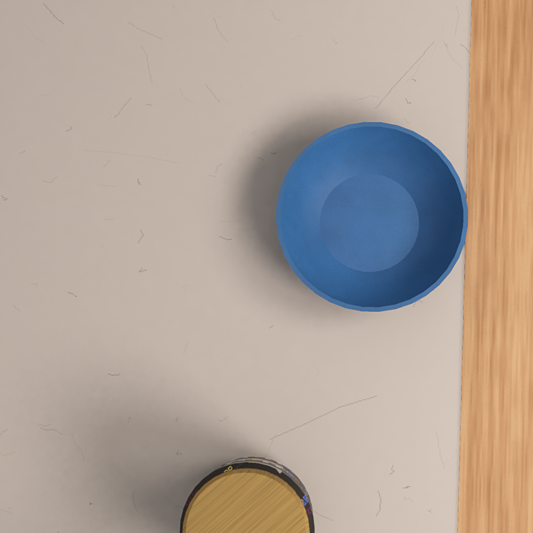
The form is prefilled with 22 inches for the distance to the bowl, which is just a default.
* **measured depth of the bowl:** 35.5 inches
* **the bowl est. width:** 4.9 inches
